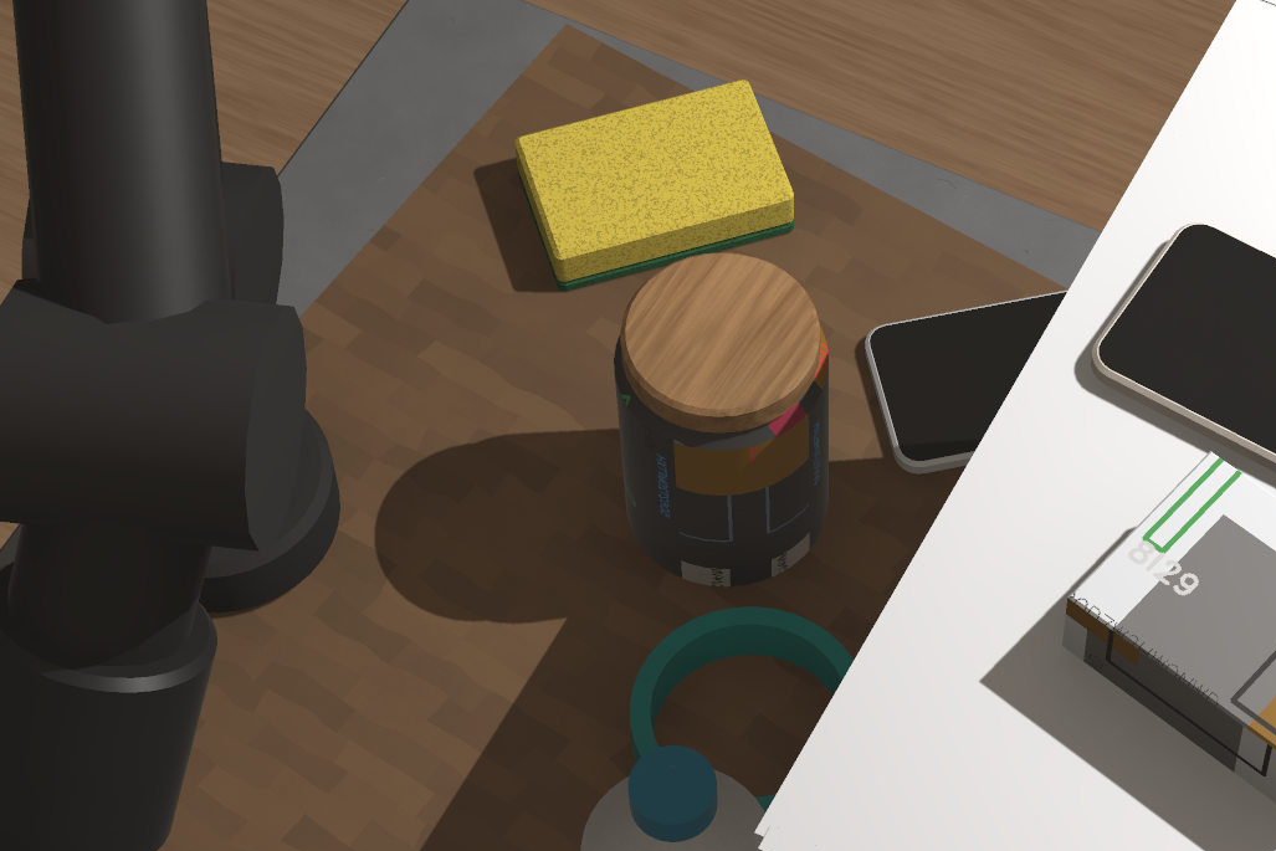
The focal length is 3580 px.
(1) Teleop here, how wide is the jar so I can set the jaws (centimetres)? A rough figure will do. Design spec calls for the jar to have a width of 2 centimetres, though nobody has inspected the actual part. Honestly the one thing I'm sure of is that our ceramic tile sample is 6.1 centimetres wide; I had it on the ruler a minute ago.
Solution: Looks like 8 centimetres.
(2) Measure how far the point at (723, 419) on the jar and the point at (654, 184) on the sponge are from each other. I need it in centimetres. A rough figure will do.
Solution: roughly 21 centimetres
